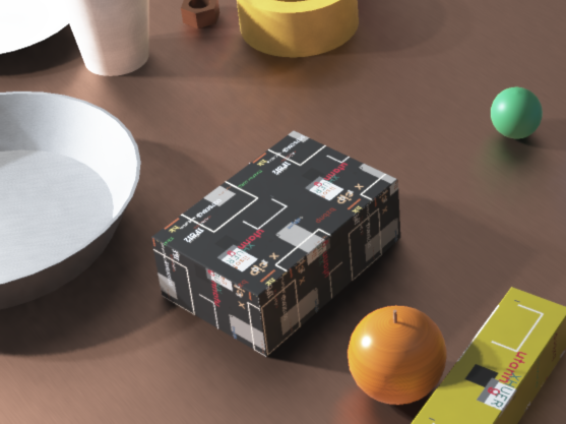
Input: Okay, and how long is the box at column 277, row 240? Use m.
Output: 0.167m
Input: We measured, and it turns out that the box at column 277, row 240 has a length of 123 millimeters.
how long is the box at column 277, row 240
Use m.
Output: 0.123m
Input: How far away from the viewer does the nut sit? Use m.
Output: 0.982m
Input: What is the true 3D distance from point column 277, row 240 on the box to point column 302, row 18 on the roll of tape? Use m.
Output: 0.234m
